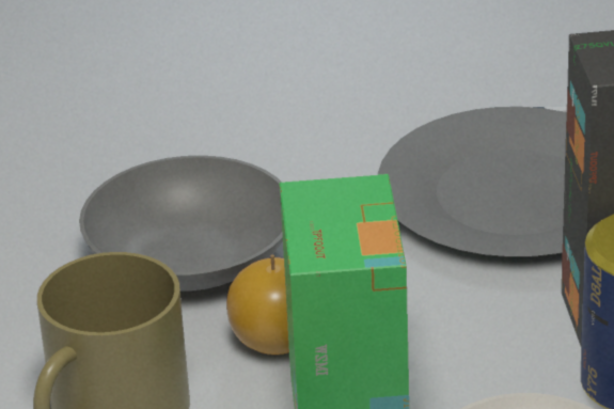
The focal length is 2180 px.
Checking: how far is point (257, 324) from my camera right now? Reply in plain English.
Point (257, 324) has a depth from the camera of 4.5 ft.

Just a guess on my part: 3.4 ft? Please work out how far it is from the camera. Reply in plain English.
Point (257, 324) sits 4.5 ft from the camera.

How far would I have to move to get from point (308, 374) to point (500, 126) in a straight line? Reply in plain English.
The vector from point (308, 374) to point (500, 126) has a length of 1.3 ft.

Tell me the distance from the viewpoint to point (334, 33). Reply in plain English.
Point (334, 33) sits 5.7 ft from the camera.

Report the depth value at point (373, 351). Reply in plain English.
The distance between the lens and point (373, 351) is 4.1 ft.

